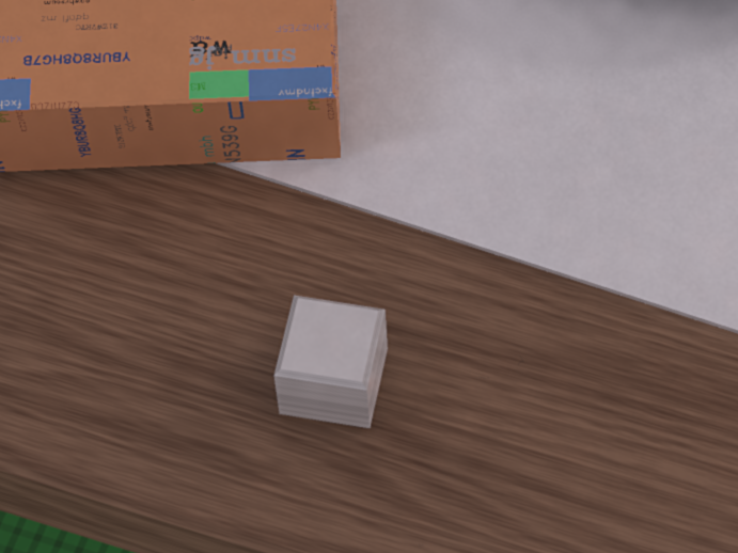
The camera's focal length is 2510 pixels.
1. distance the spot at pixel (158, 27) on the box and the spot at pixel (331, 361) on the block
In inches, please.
3.9
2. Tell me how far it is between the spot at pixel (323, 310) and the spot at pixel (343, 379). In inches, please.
0.7
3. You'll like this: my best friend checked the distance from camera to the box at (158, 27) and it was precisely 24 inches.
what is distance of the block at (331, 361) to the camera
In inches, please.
22.4
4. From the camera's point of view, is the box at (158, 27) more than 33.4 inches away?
Nope
